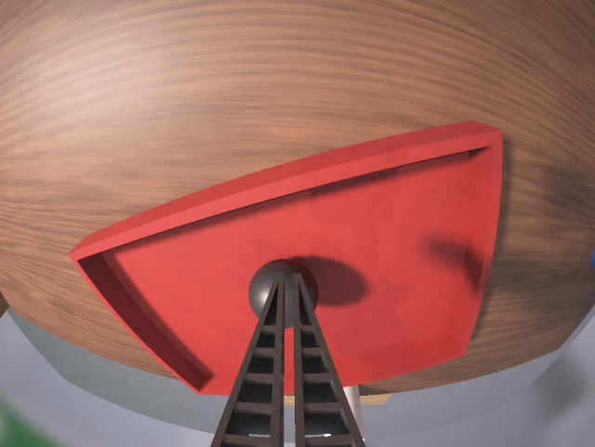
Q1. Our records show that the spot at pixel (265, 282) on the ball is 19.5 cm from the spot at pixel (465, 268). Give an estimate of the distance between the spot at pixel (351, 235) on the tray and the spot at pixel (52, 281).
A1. 43.9 cm

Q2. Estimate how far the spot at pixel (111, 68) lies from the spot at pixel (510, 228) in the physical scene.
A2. 39.4 cm

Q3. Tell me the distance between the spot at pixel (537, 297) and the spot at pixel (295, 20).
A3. 46 cm

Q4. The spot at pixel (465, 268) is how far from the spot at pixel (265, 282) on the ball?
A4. 19.5 cm

